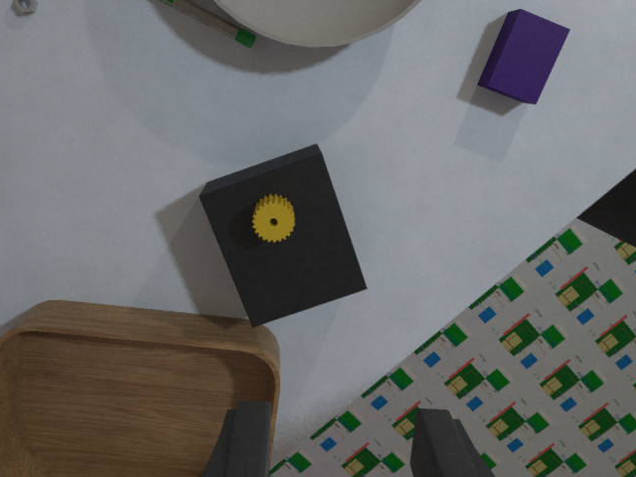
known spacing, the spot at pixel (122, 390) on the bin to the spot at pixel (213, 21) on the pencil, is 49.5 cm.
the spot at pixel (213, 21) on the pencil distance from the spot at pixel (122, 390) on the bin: 49.5 cm
